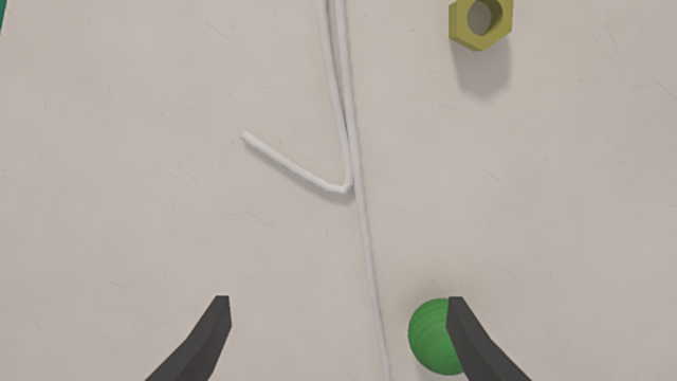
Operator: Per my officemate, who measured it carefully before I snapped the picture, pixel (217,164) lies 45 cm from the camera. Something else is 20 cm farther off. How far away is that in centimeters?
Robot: 65 cm
